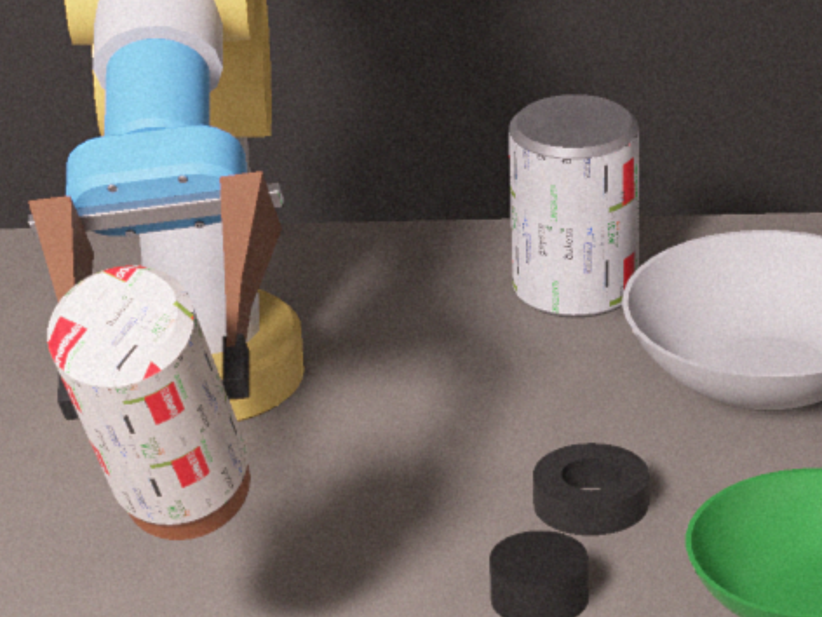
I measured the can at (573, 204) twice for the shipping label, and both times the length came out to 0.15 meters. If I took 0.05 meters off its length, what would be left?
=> That would be 0.1 meters.
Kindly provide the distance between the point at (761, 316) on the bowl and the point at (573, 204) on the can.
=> 0.15 meters
